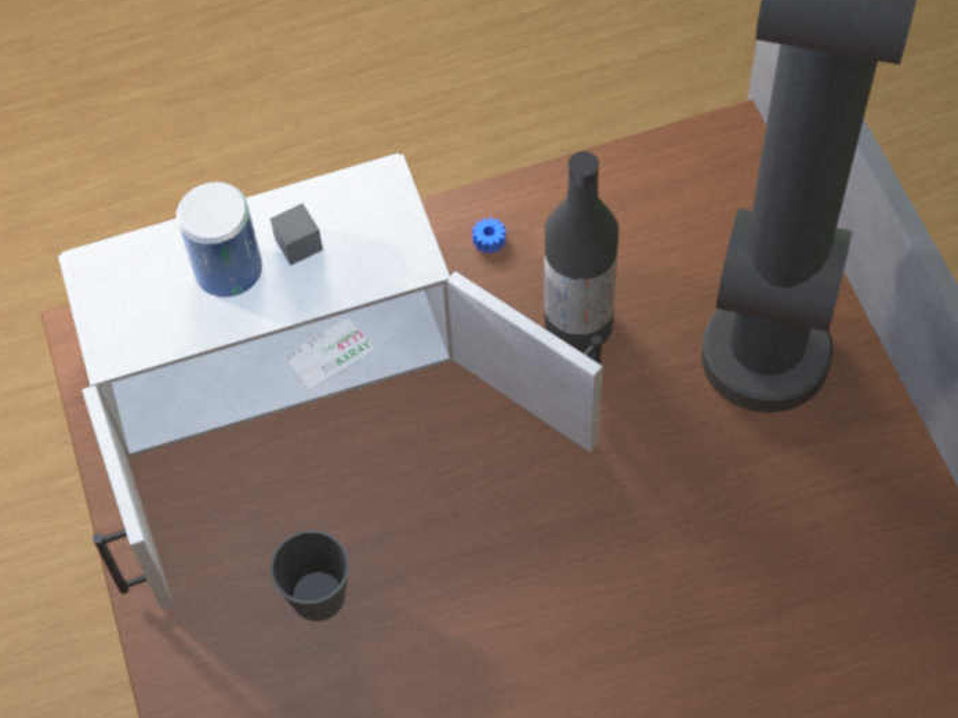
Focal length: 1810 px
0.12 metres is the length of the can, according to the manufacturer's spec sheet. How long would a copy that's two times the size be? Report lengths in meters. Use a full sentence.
That would be 0.24 metres.
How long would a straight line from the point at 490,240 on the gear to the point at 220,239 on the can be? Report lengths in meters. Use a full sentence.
The distance from the point at 490,240 on the gear to the point at 220,239 on the can is 0.4 metres.
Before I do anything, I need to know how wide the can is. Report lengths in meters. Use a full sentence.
For the can, the width is 0.07 metres.
